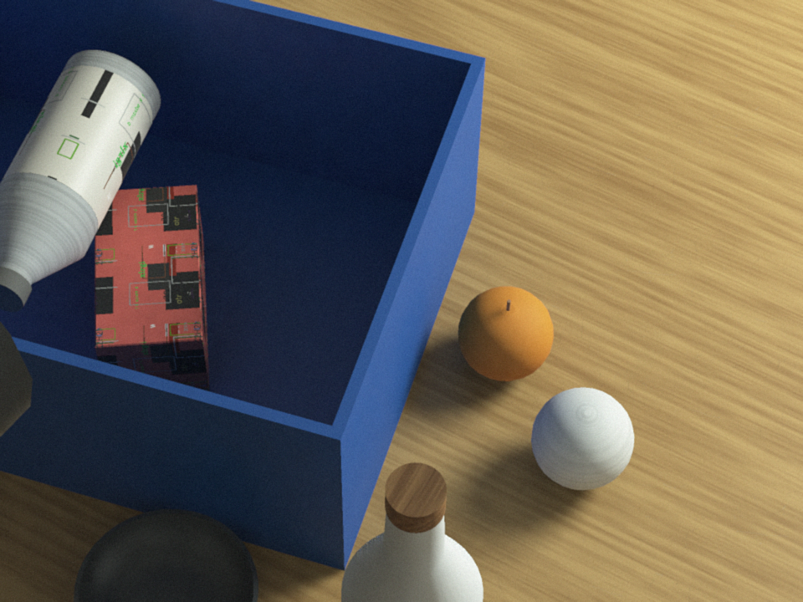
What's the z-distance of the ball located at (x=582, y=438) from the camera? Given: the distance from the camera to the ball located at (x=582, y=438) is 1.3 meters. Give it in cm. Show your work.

Distance ≈ 130.0 cm, as given
No estimate is needed, so the answer is 130.0 cm.
